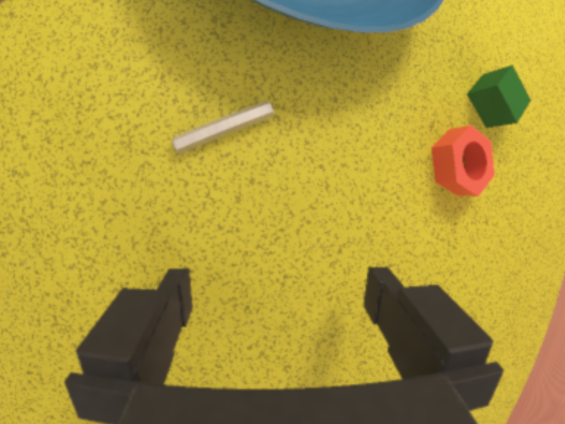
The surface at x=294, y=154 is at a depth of 17.9 cm.
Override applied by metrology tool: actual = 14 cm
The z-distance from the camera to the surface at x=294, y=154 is 14 cm.
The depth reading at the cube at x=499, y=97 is 14.9 cm.
